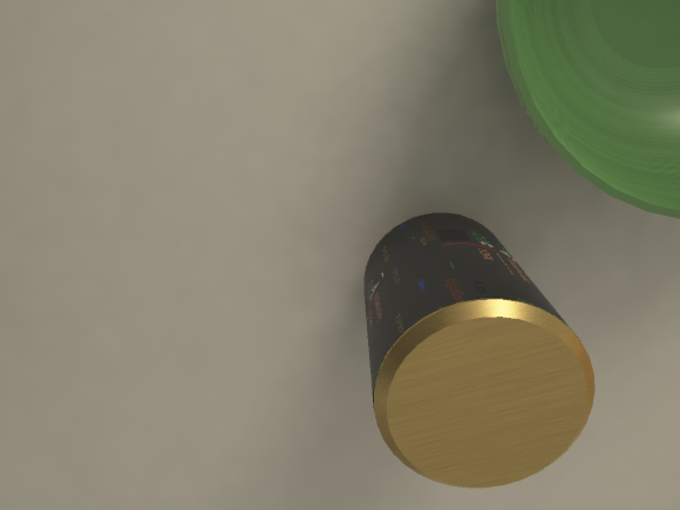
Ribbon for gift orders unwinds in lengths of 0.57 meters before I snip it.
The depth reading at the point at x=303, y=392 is 0.31 meters.
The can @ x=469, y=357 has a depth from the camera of 0.18 meters.
